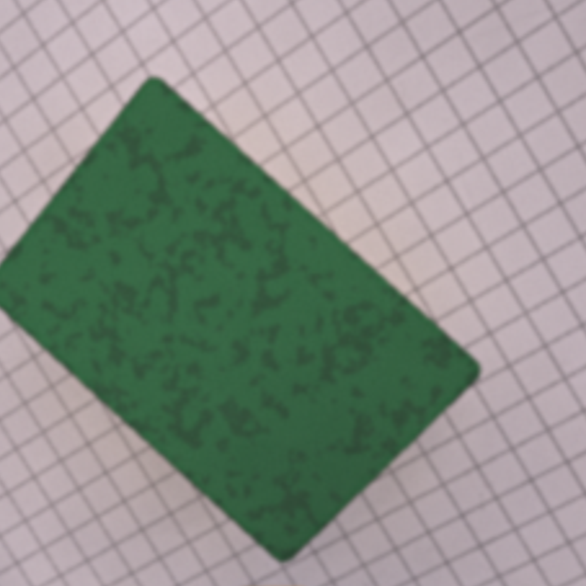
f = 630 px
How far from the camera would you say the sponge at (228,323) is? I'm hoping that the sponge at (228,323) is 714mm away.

139mm

